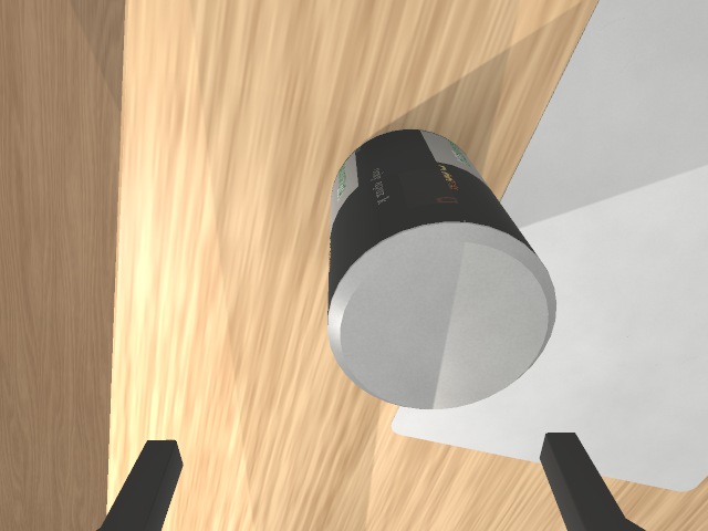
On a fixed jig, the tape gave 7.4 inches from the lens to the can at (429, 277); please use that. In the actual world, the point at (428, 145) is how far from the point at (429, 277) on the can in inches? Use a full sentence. Measured in 3D, the distance from the point at (429, 277) on the can to the point at (428, 145) is 4.1 inches.
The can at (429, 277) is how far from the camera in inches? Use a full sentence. In camera coordinates, the can at (429, 277) has a depth of 7.4 inches.
